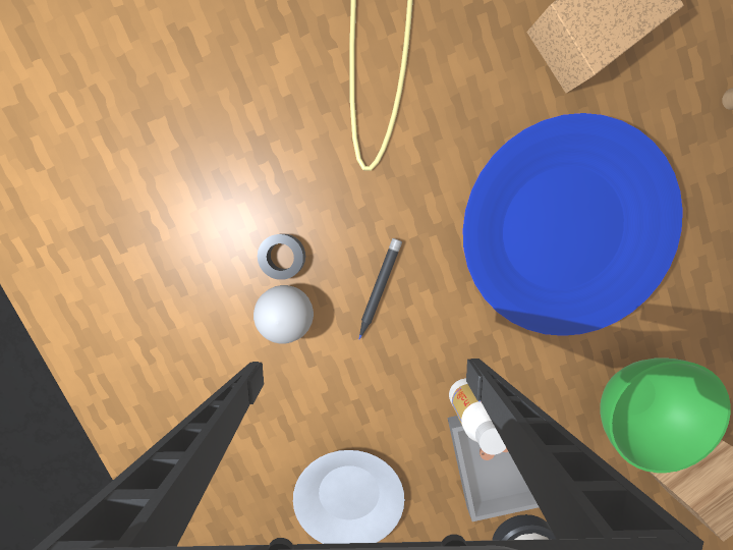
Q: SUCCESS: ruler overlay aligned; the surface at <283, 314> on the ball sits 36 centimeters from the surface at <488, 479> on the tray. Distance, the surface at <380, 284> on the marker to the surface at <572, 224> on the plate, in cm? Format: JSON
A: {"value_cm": 24.3}
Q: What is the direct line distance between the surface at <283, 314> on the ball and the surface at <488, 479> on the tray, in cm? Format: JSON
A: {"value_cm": 36}
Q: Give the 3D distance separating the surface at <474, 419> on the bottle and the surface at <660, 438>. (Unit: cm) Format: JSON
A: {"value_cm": 27}
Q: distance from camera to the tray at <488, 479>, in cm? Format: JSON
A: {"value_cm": 46.9}
